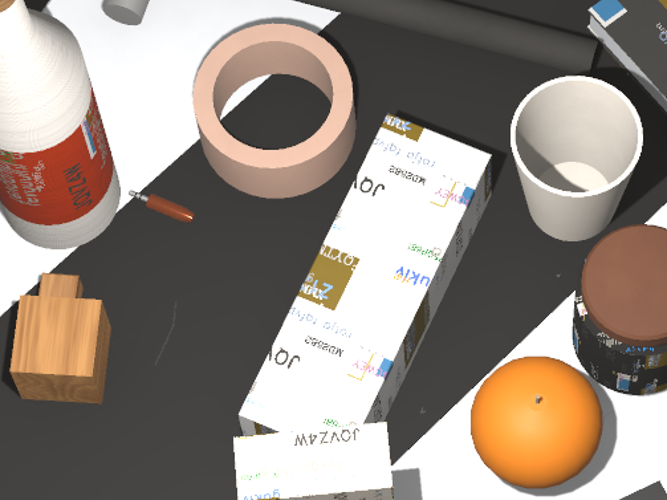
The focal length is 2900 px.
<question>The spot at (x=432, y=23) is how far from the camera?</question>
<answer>1.88m</answer>
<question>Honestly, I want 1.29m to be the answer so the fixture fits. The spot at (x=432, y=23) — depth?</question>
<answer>1.88m</answer>
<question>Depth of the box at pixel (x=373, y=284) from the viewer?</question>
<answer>1.77m</answer>
